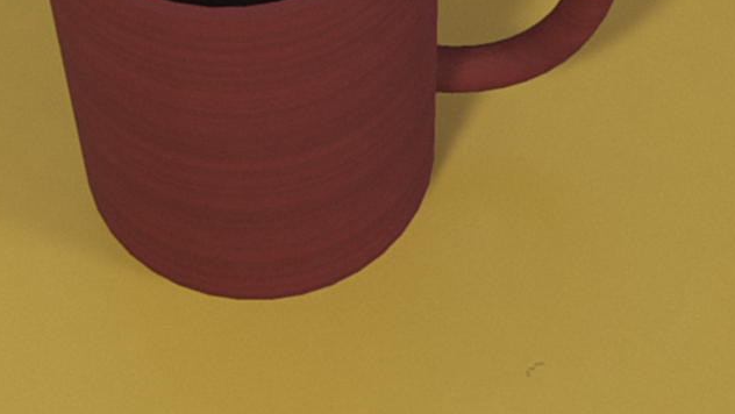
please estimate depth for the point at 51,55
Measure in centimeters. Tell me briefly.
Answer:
Close to 56.3 cm.
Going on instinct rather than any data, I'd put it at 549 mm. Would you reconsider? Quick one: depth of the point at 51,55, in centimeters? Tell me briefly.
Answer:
Roughly 56.3 cm from the viewpoint.
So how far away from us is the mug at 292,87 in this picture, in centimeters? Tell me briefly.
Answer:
The mug at 292,87 sits about 46.2 cm away.
